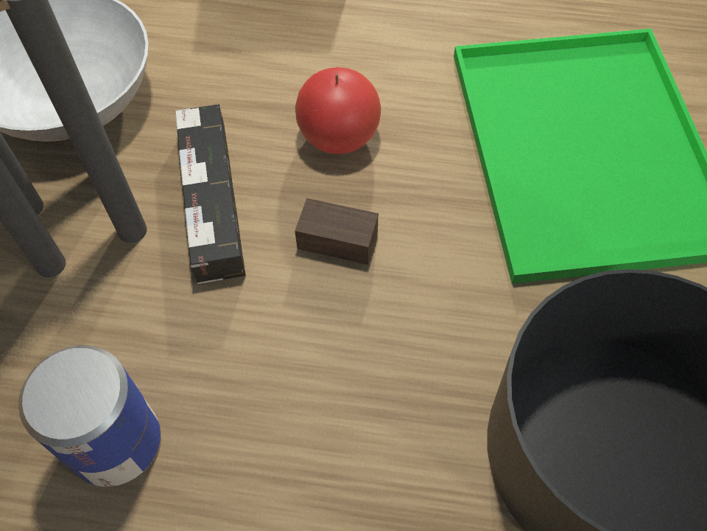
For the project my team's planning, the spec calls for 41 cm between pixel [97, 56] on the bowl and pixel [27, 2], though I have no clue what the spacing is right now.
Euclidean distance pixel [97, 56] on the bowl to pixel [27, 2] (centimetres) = 35.9
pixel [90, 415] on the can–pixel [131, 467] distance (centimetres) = 8.5
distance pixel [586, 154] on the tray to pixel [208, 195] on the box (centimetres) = 37.2
